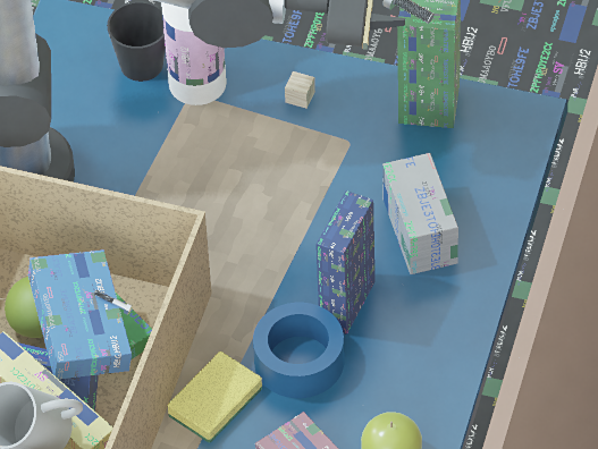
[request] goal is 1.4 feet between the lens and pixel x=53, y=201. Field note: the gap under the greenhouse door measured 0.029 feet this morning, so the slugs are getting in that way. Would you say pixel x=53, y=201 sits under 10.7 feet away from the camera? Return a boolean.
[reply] False
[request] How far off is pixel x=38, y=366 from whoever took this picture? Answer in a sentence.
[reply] The camera sees pixel x=38, y=366 at a depth of 14.5 feet.
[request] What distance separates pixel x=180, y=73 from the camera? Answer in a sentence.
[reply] The depth of pixel x=180, y=73 is 15.6 feet.
